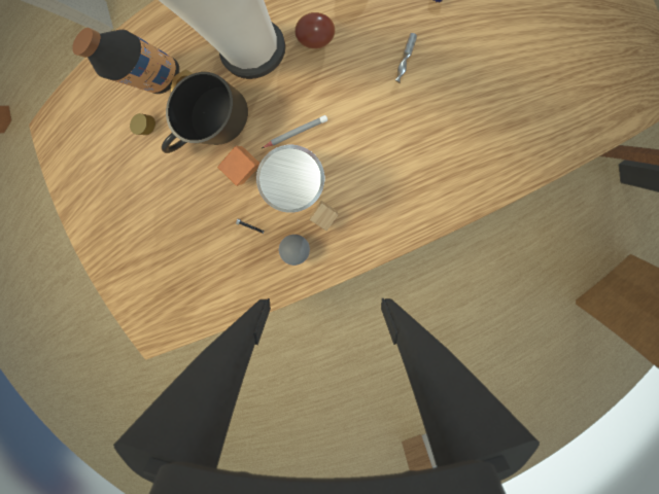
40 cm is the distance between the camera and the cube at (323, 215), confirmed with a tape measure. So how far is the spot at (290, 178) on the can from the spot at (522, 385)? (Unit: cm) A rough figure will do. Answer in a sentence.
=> It comes to 250 cm.
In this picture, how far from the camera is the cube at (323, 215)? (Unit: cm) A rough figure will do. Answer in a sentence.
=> The camera is 40 cm from the cube at (323, 215).
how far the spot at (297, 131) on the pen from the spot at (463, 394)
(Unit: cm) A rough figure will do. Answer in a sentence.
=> I get 38 cm.
